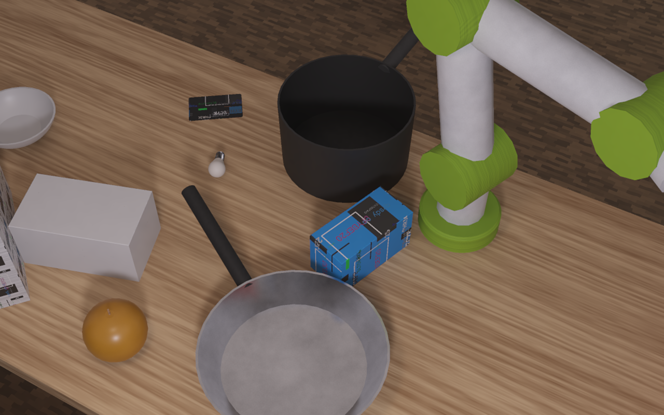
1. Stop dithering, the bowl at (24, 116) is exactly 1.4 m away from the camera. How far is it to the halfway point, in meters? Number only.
0.7
